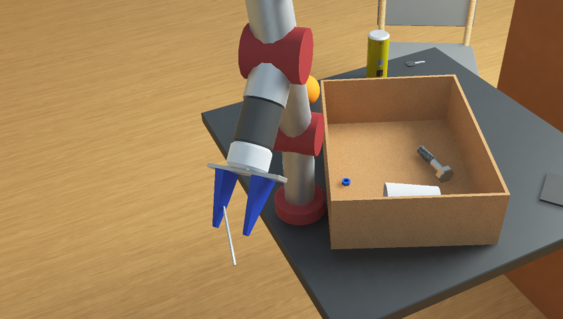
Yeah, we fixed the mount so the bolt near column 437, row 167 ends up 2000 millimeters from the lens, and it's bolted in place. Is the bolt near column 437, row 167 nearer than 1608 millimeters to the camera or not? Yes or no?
no
